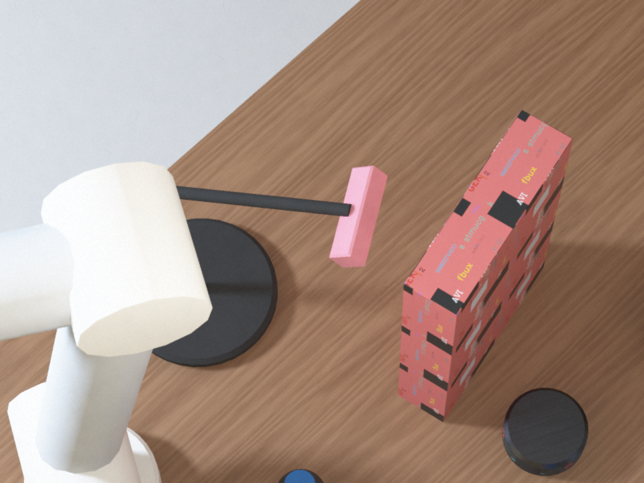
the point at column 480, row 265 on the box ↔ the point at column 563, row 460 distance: 32 cm
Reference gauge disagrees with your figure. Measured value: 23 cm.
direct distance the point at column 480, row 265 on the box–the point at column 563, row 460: 23 cm
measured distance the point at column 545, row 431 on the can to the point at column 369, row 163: 26 cm
